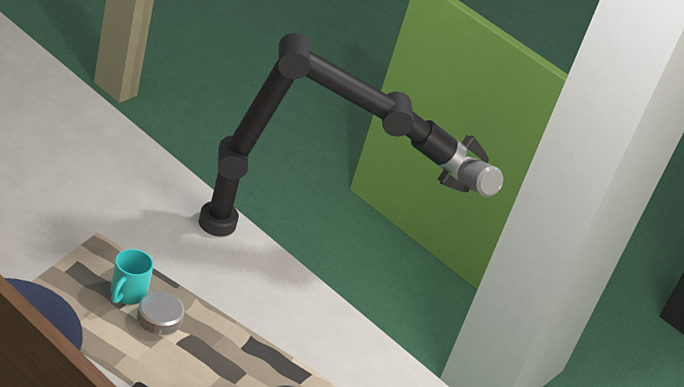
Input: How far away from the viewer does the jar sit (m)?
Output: 2.67 m
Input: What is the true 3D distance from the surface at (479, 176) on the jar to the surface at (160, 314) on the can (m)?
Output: 0.67 m
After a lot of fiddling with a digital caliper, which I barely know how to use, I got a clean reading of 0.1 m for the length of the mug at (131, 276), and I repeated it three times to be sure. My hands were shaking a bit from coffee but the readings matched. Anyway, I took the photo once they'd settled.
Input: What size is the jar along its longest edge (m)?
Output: 0.09 m
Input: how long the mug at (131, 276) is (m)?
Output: 0.1 m
